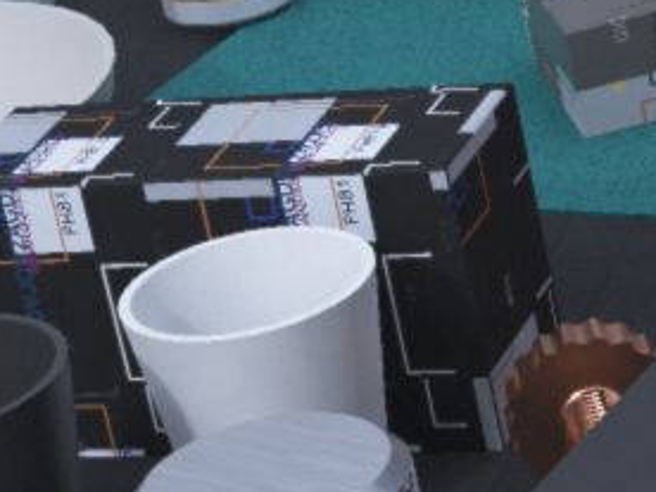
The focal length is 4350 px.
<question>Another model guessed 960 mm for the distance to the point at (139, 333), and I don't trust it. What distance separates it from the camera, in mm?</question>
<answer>1173</answer>
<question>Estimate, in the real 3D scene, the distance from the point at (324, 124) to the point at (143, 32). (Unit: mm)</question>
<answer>383</answer>
